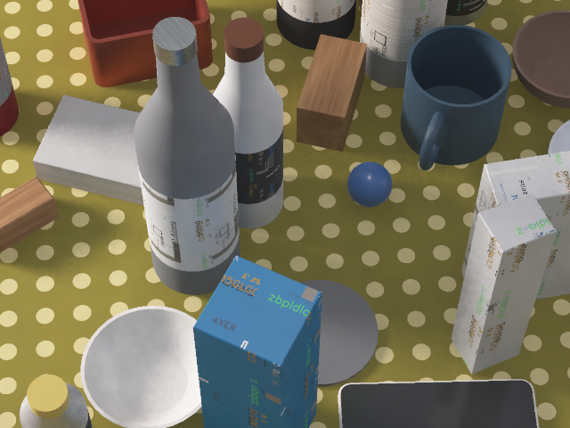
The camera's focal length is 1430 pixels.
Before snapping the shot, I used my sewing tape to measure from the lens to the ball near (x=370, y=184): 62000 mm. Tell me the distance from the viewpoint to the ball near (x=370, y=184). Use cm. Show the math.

62000 mm can't be right, so I'll go by the picture.
Actual size ≈ 3.9 cm
Edges: (347, 184), (392, 184)
Apparent size = 392 - 347 = 45 px
Distance = focal length * actual size / apparent size = 1430 * 3.9 / 45 = 123.9 cm
